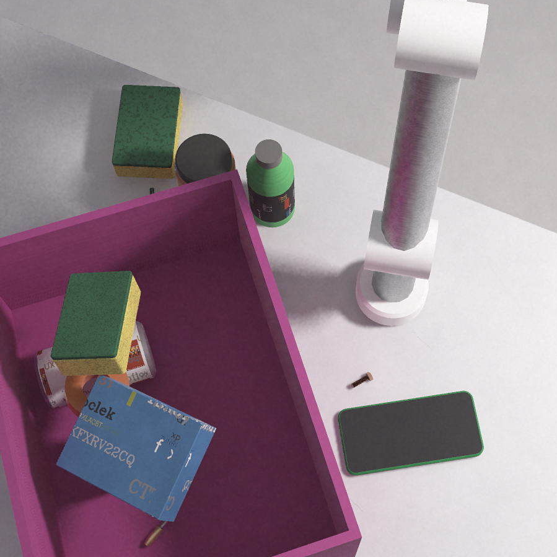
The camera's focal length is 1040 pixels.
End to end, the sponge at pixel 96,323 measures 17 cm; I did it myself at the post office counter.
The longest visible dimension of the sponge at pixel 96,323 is 17 cm.
